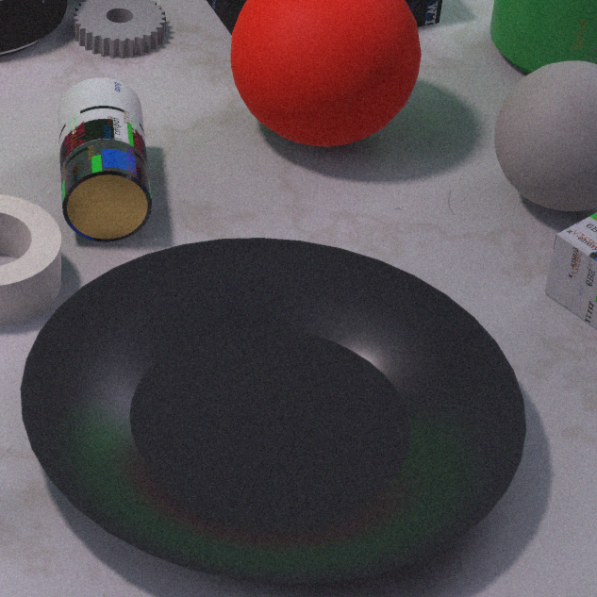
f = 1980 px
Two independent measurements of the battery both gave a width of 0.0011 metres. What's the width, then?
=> About 0.032 metres, going by the photo. Is 0.0011 metres a typo?
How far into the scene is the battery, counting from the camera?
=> 0.723 metres
